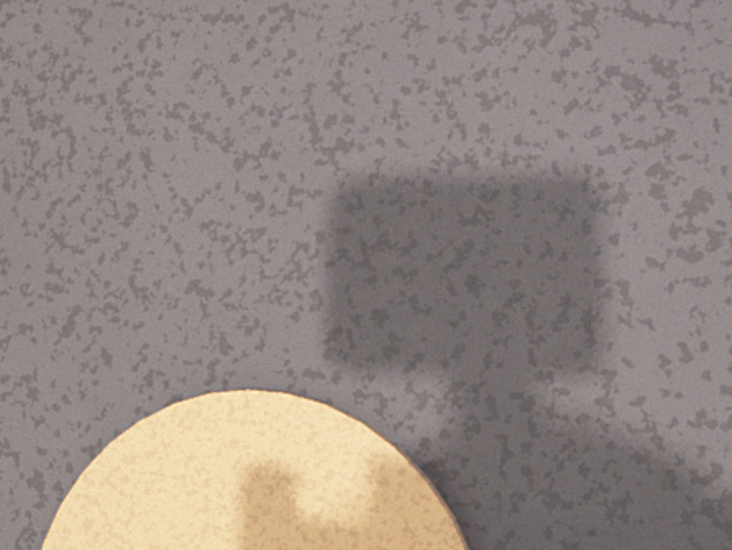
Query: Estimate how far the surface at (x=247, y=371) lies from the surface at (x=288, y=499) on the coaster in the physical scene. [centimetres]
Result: Approximately 3 centimetres.
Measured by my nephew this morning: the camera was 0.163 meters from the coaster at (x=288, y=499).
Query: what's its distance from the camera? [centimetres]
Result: 16.3 centimetres.
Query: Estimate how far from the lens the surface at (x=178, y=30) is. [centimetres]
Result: Approximately 19.2 centimetres.
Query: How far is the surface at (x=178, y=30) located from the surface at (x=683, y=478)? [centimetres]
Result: Approximately 15.3 centimetres.
